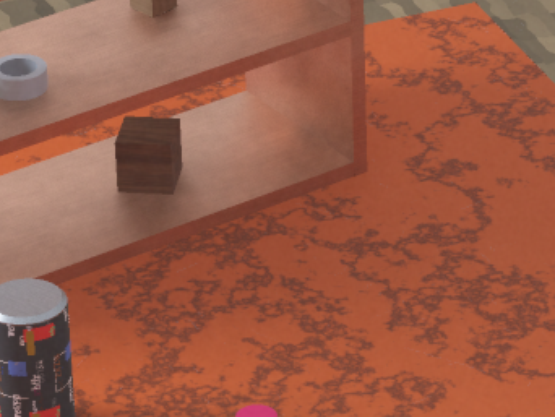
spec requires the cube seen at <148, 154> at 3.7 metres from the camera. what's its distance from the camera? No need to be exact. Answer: 3.3 metres
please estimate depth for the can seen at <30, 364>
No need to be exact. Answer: 3 metres
